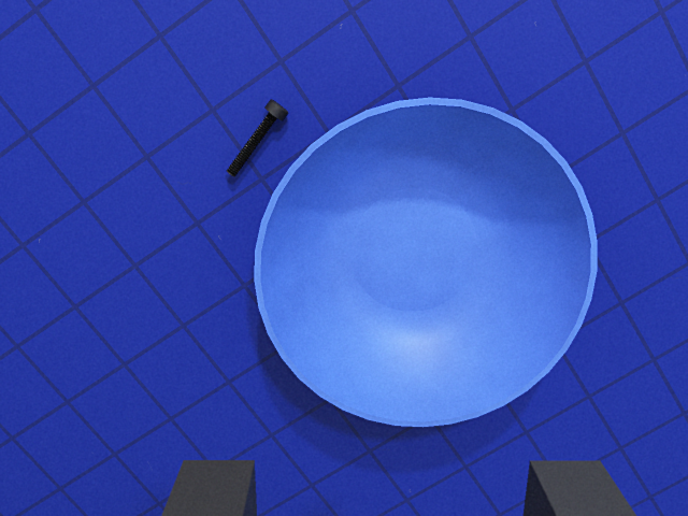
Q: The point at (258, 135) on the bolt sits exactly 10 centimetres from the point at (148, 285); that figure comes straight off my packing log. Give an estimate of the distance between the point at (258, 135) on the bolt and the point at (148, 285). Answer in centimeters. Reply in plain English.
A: From what you told me, 10 centimetres.
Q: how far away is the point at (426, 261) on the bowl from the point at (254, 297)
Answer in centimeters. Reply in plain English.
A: 9 centimetres
